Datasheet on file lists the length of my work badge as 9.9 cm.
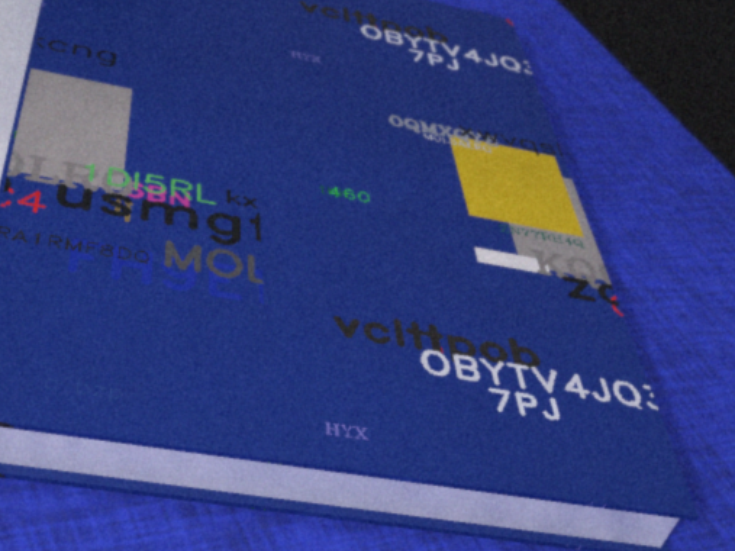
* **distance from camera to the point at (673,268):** 29.7 cm
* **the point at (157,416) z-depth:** 19.3 cm
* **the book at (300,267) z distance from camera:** 23.3 cm
